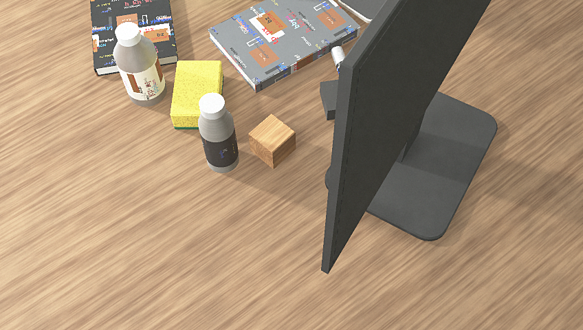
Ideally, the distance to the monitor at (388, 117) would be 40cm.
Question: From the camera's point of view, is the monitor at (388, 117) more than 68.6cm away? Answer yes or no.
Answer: No

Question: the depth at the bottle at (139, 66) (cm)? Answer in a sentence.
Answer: Measured from the camera, the bottle at (139, 66) is 78.7cm away.

